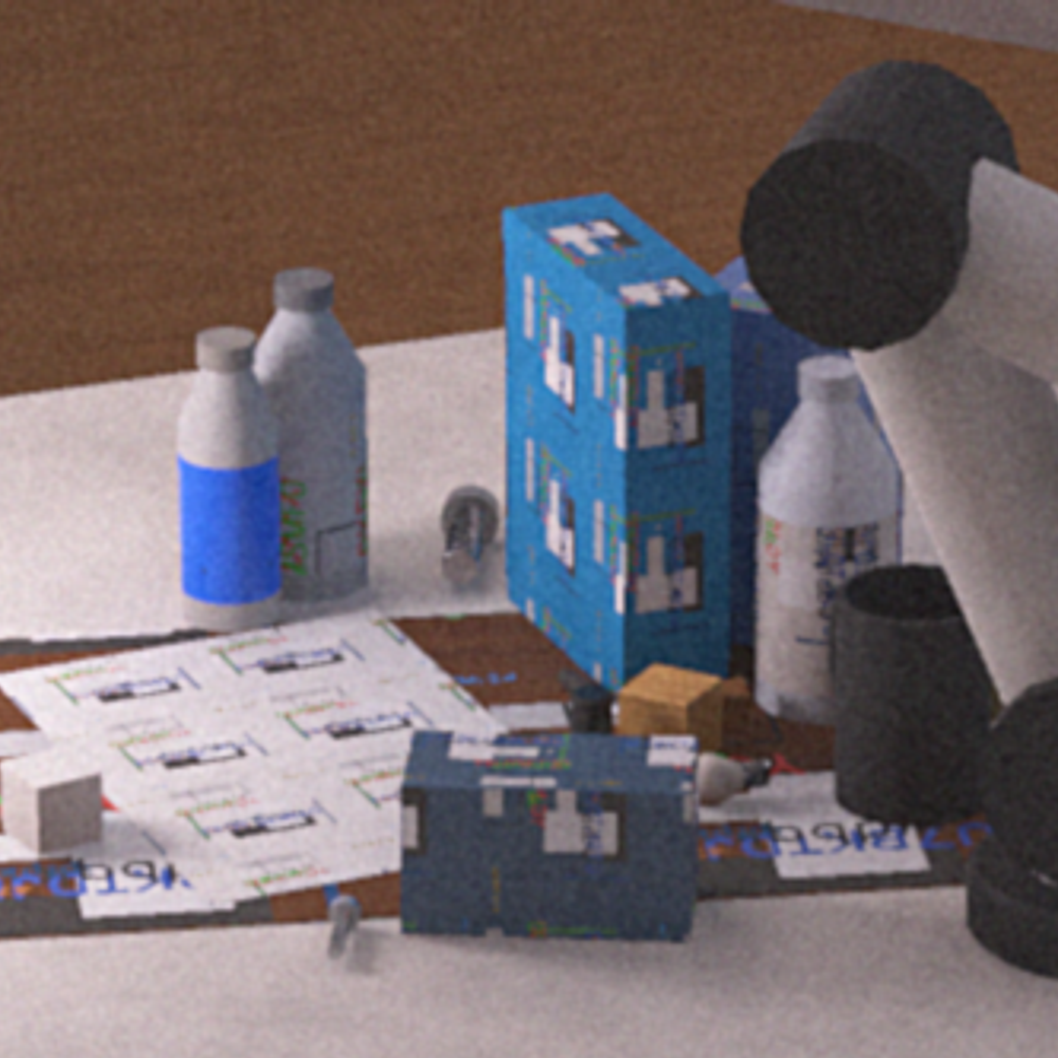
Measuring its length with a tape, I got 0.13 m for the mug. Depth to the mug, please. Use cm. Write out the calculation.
Real size = 13.0 cm (from the question)
Opposite edges: (908, 563), (908, 824)
Size in the image = 824 - 563 = 261 px
Focal length ≈ 8530 px
Distance = focal length * real size / size in the image = 8530 * 13.0 / 261 = 424.9 cm
